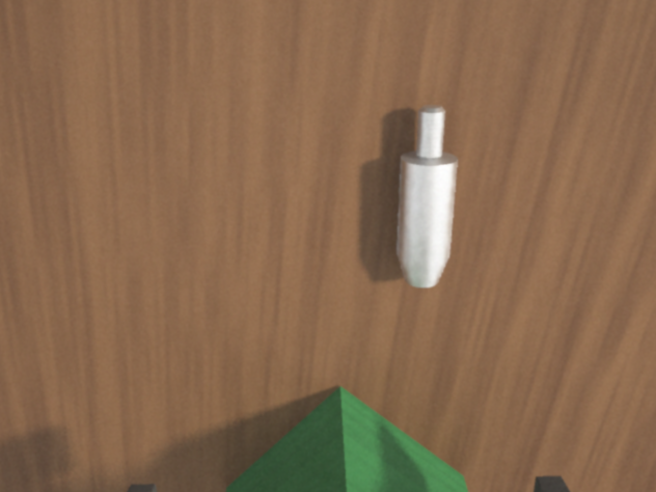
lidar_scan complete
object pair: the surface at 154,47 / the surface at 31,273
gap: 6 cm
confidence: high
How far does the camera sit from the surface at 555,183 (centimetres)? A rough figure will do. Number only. 13
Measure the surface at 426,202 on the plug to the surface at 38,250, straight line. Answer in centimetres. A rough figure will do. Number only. 9
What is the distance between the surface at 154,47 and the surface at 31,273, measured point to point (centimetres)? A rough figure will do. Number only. 6
